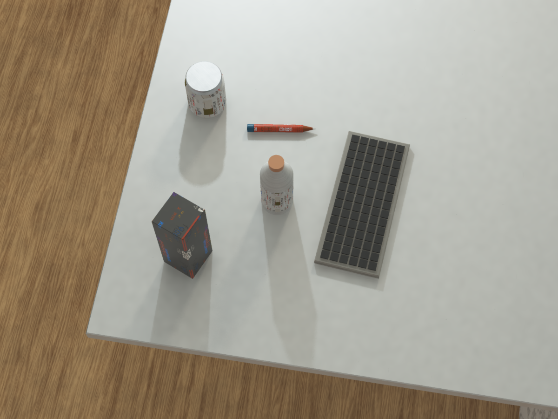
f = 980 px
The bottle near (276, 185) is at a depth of 6.1ft.
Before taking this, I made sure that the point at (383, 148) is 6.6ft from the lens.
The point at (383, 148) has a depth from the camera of 6.6ft.
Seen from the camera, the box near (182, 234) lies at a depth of 5.7ft.
